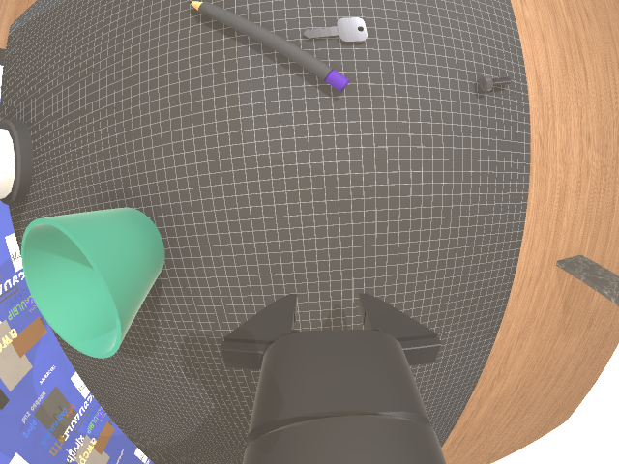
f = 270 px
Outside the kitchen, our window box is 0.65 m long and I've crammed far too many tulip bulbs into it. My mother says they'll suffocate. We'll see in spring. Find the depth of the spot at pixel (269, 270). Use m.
~0.185 m
